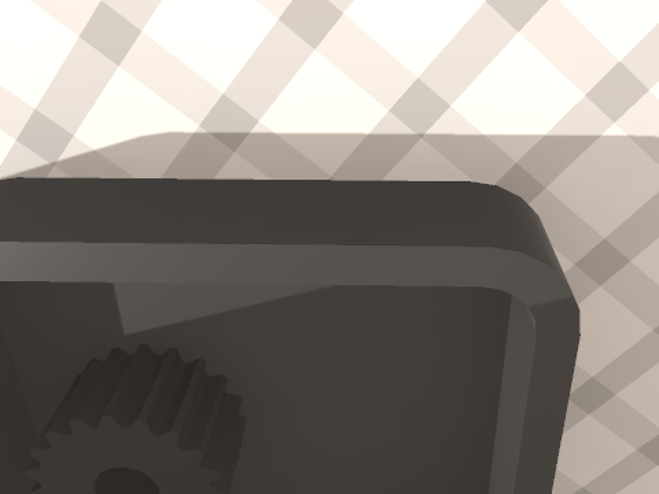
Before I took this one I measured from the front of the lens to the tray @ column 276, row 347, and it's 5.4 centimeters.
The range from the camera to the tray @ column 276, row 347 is 5.4 centimeters.
